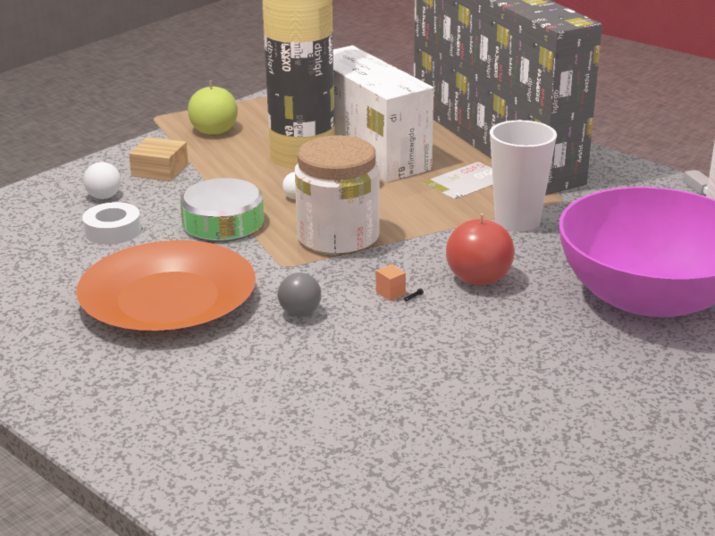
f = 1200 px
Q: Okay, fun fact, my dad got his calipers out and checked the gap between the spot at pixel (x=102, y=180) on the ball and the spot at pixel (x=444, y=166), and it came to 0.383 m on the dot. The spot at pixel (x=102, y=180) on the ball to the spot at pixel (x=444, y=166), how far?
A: 0.383 m
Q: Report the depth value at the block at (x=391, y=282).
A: 1.103 m
